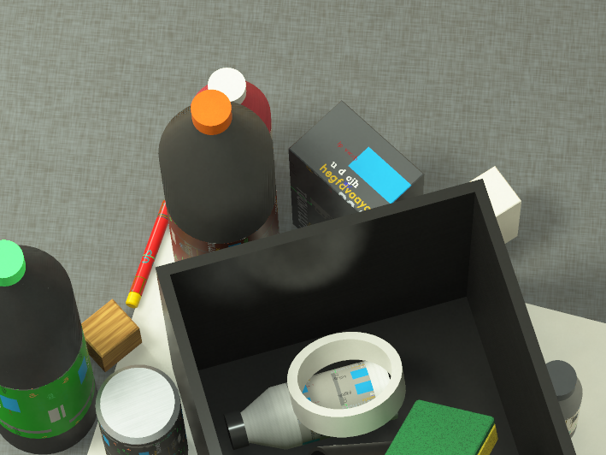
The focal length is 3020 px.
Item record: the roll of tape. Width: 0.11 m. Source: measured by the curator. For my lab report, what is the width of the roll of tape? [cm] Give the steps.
Real span ≈ 11.0 cm (as stated)
No estimate is needed, so the answer is 11.0 cm.
